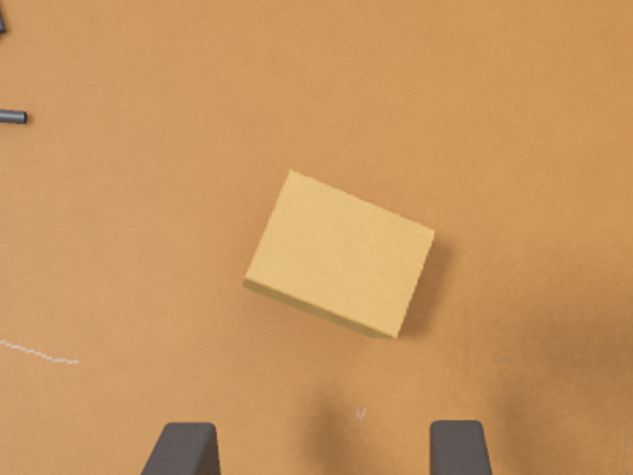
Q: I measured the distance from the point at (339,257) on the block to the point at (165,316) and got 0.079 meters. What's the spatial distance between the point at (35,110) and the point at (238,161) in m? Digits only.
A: 0.078
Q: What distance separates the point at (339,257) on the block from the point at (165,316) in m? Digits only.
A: 0.079
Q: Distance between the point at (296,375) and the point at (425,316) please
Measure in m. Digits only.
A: 0.057
